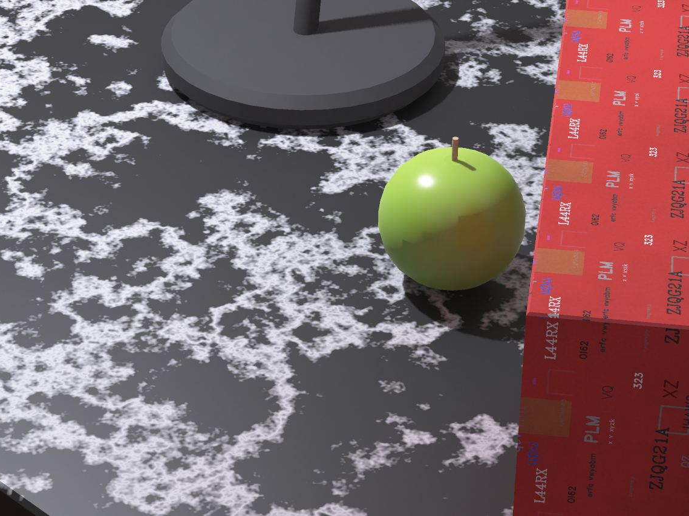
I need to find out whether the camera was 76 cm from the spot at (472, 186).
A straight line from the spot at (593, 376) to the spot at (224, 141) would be 43.4 cm long.
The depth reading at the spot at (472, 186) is 95.4 cm.
